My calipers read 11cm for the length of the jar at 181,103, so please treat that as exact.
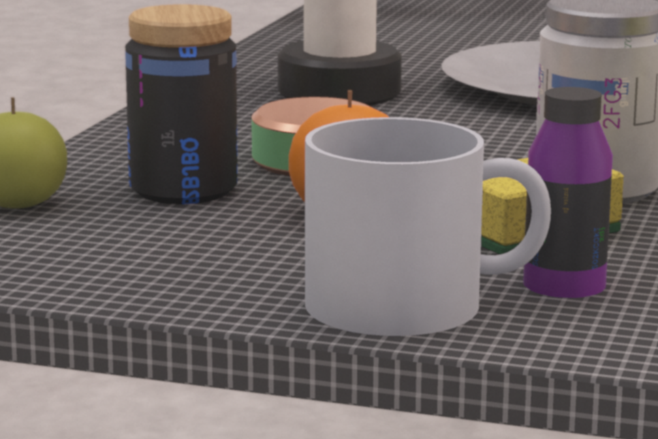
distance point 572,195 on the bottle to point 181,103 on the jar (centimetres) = 23.8
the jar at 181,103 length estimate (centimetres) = 11
